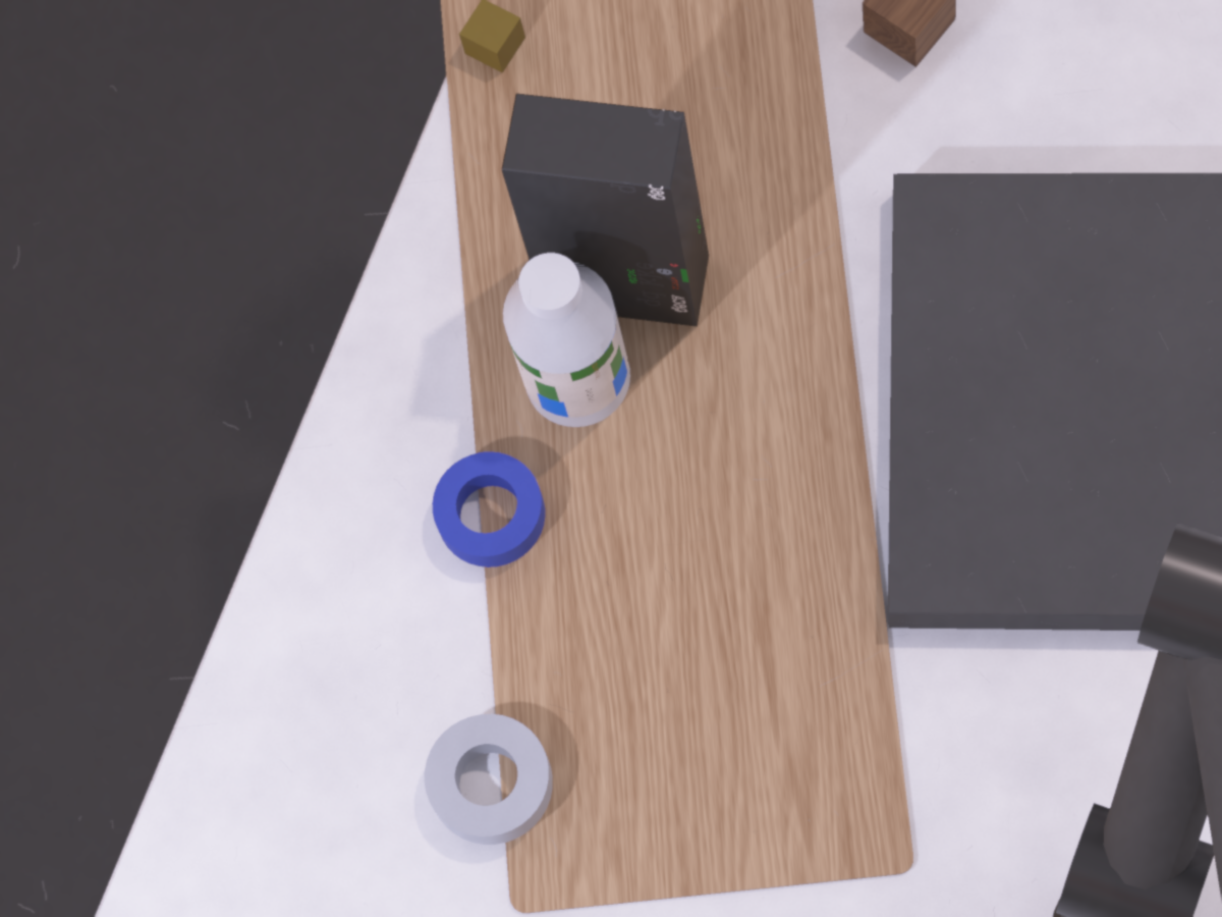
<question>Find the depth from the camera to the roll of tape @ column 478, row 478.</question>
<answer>approximately 1.75 m</answer>
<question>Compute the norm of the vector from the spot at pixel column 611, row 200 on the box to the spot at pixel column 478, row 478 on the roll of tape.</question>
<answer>approximately 0.19 m</answer>
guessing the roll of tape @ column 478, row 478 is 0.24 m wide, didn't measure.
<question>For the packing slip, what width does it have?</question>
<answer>approximately 0.06 m</answer>
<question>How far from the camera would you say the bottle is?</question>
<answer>approximately 1.68 m</answer>
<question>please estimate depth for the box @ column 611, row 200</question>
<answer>approximately 1.64 m</answer>
